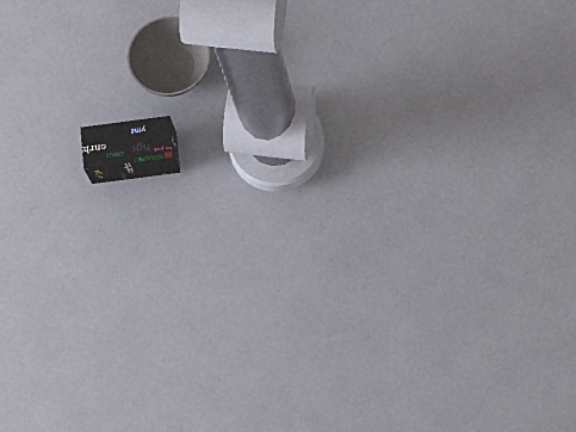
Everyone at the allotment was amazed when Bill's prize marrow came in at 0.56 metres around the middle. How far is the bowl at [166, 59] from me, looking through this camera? 3.33 metres.
